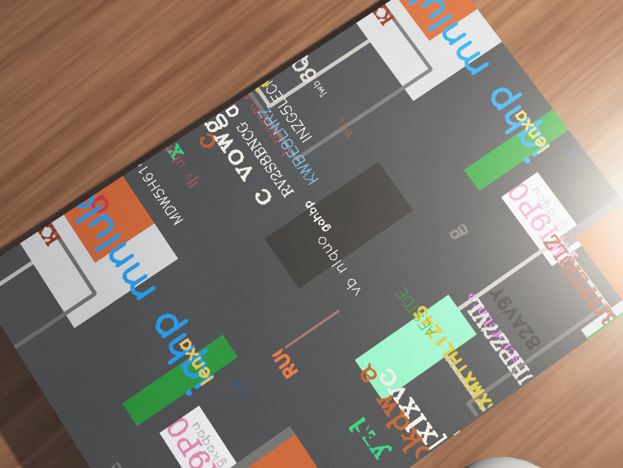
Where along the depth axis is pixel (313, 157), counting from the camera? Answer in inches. ~15.2 inches
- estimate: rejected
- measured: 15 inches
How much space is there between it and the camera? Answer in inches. 15 inches
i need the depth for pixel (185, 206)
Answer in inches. ~14.9 inches
